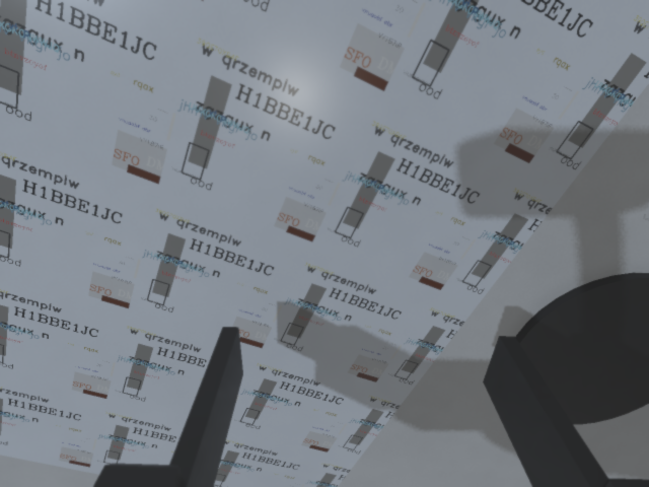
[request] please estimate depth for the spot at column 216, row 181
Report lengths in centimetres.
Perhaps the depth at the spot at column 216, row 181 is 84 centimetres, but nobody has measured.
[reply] Estimated at 12.3 centimetres.
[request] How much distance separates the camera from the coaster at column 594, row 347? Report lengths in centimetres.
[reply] I'd say 16 centimetres.
